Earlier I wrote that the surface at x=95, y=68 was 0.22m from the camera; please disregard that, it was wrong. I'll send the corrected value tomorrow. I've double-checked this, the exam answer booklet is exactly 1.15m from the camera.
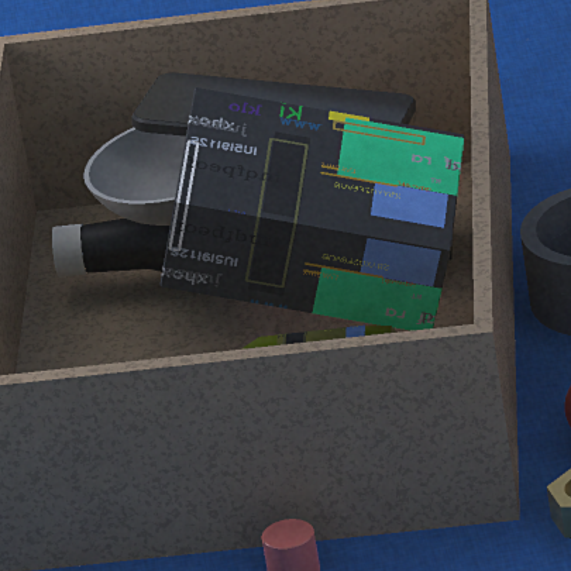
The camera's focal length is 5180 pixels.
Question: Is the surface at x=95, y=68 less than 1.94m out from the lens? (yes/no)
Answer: no

